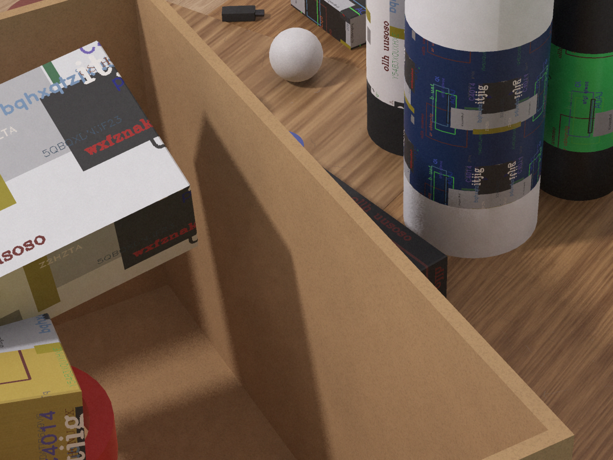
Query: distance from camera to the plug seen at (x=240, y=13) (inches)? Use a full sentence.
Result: Seen from the camera, the plug seen at (x=240, y=13) lies at a depth of 48.5 inches.
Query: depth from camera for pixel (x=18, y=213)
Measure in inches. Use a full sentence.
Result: The camera sees pixel (x=18, y=213) at a depth of 28.7 inches.
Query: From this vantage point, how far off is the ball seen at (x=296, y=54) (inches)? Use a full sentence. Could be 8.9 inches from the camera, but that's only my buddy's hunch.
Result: The ball seen at (x=296, y=54) is at a depth of 44.8 inches.
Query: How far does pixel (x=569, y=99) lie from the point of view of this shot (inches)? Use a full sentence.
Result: Seen from the camera, pixel (x=569, y=99) lies at a depth of 39.3 inches.
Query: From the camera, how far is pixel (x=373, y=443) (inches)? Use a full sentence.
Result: Pixel (x=373, y=443) sits 29.6 inches from the camera.
